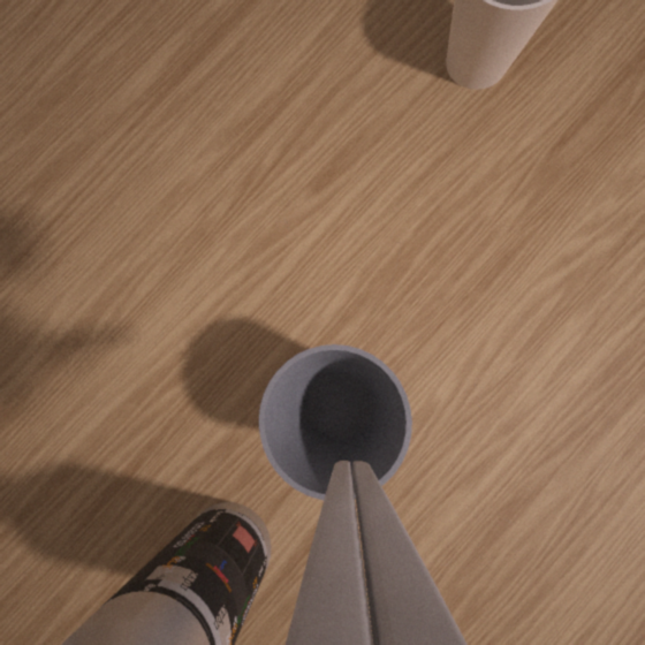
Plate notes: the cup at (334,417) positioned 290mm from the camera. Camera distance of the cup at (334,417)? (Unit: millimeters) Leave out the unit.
290
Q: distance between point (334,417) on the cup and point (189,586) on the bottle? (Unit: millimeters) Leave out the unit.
139
